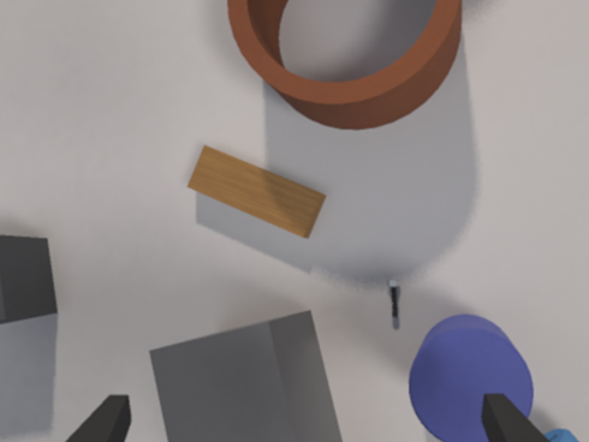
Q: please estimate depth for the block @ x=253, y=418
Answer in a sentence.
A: It's about 22.4 cm away.
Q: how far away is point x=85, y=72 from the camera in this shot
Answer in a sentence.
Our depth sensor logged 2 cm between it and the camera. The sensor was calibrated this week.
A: Roughly 32.8 cm. The 2 cm figure must have the wrong number or unit.
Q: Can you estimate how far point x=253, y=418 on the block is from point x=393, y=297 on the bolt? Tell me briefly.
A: Roughly 8.7 cm in a straight line.
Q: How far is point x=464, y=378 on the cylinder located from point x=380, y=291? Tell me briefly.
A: Approximately 7.8 cm.
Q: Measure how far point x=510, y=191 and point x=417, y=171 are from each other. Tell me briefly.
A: Looks like 4 cm.
